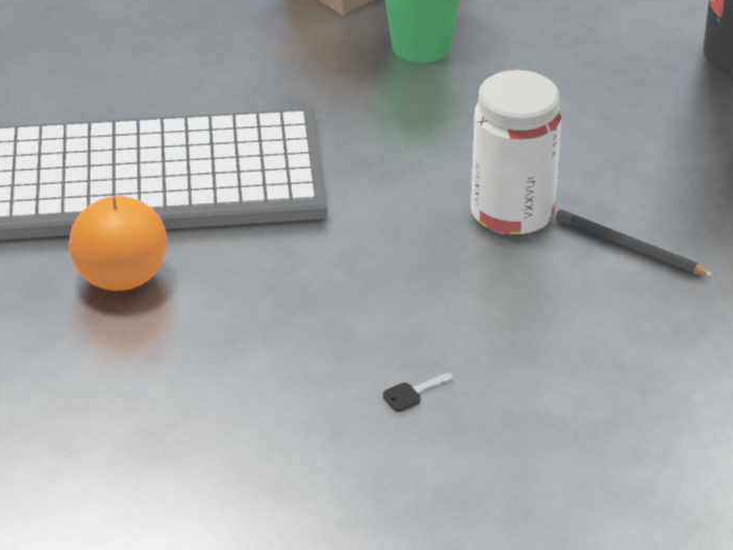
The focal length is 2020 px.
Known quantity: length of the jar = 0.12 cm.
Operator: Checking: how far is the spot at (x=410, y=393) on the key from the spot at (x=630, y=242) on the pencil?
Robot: 0.23 m
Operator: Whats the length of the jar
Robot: It looks closer to 0.12 m, so I'd double-check that 0.12 cm.
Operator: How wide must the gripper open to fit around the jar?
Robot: 0.06 m
